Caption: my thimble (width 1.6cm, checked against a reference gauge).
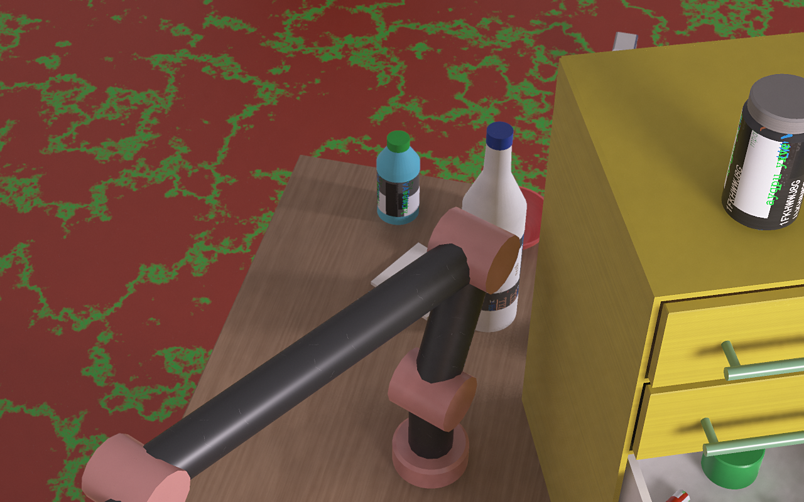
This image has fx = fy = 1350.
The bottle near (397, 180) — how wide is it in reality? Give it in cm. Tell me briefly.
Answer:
5.6cm wide.
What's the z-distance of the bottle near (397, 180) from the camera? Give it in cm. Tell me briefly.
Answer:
177.4cm or so.
